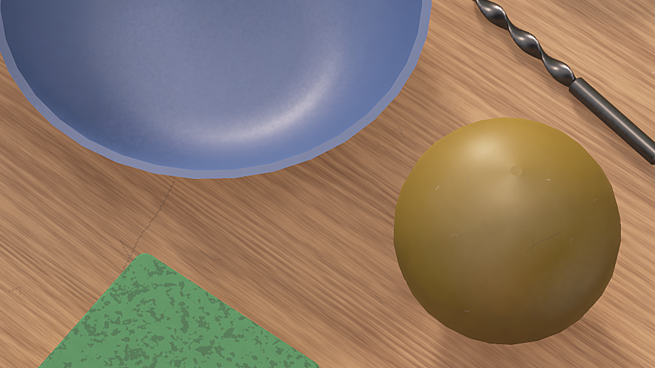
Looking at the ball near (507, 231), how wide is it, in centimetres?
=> 6.6 centimeters
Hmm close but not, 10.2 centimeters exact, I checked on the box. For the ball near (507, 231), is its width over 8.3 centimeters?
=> Yep
